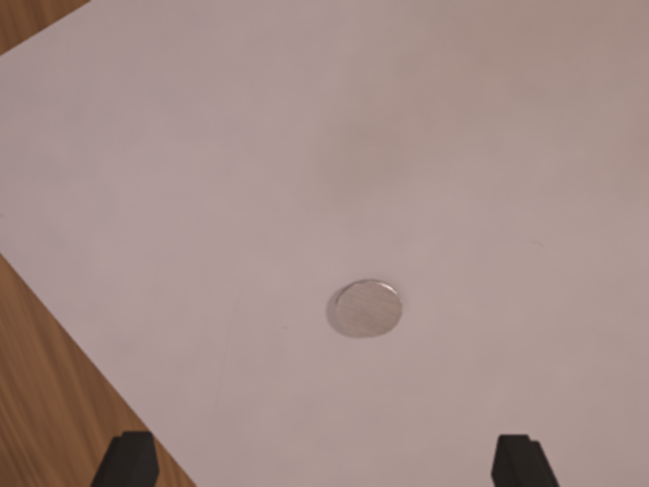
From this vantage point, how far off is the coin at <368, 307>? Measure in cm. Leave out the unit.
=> 18.3
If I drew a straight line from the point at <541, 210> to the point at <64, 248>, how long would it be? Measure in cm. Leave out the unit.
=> 15.5
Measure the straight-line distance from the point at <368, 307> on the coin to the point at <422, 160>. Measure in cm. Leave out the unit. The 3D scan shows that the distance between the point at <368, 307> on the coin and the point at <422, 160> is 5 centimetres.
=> 5
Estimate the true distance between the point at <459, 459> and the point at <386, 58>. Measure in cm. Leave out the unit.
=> 14.8
